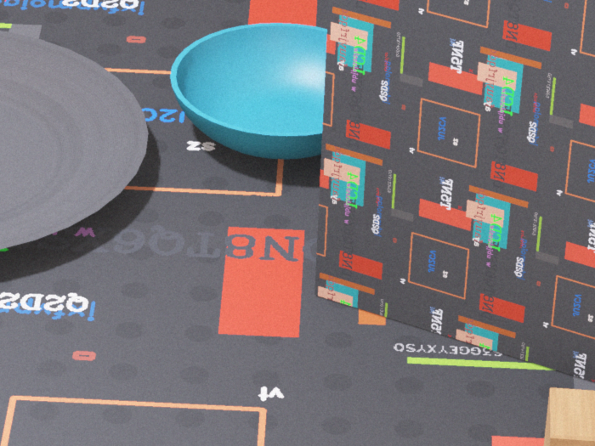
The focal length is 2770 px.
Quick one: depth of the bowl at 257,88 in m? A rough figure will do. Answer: 1.5 m
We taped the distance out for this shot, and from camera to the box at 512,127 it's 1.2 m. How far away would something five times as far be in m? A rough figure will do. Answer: 6 m
